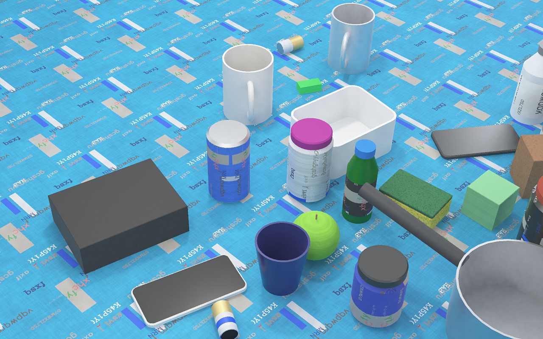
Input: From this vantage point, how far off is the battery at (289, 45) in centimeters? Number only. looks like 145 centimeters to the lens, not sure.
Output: 152.8
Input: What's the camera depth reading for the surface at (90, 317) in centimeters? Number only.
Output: 104.4
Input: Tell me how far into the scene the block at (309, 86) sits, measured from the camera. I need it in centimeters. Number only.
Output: 143.4
